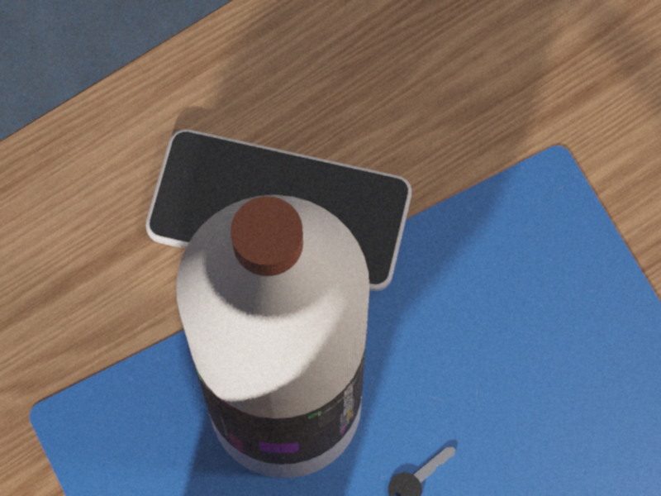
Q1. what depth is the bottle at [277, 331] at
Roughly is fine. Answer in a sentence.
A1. That's 77cm.

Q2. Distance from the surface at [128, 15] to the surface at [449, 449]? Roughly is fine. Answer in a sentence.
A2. The distance is about 112cm.

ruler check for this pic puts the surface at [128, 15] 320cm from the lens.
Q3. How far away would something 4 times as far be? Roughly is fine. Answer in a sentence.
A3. It works out to 1280cm.

